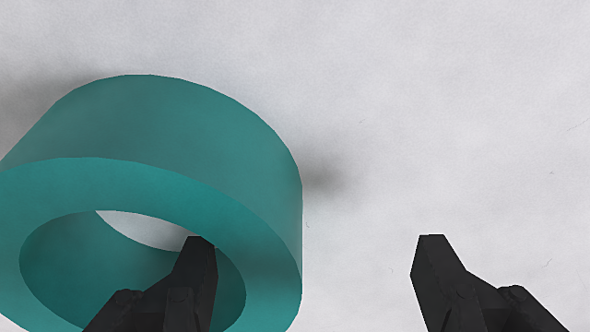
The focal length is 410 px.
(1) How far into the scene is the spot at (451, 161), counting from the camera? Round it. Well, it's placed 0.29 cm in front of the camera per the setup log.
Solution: 0.29 cm can't be right. It looks like about 17 cm.
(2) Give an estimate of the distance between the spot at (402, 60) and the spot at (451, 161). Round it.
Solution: Roughly 5 cm in a straight line.
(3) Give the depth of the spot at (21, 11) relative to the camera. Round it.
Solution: 13 cm or so.
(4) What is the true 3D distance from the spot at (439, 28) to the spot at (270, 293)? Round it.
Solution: 10 cm or so.
